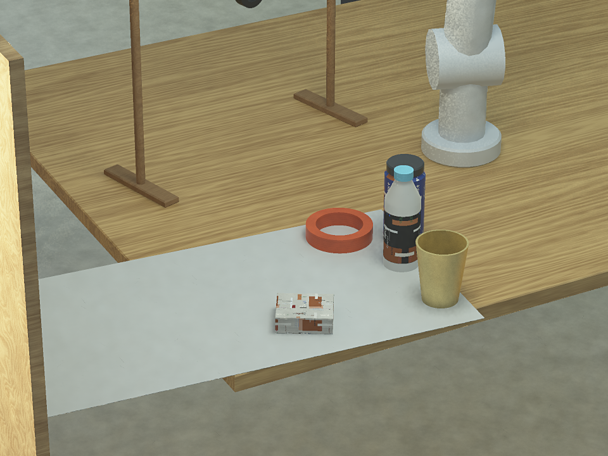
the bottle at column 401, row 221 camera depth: 3.3 m.
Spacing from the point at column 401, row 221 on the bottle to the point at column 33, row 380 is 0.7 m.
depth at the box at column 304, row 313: 3.3 m.
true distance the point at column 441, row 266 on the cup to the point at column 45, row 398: 0.7 m.
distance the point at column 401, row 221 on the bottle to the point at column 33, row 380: 0.7 m.
